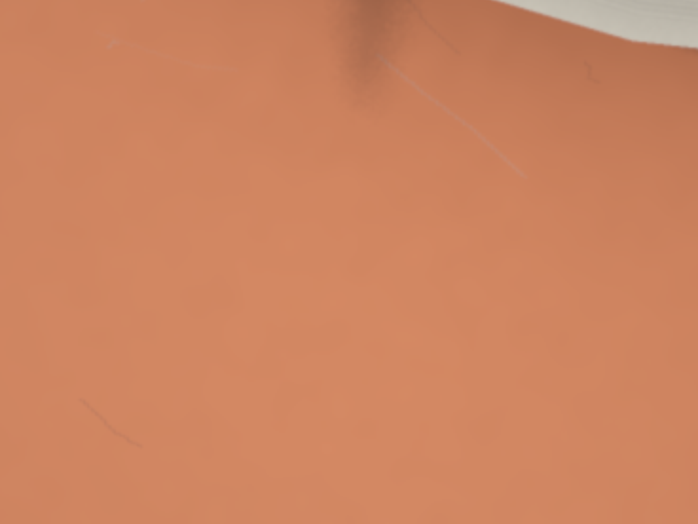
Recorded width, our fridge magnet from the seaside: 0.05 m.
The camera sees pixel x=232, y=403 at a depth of 0.15 m.
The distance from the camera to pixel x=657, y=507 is 0.14 m.
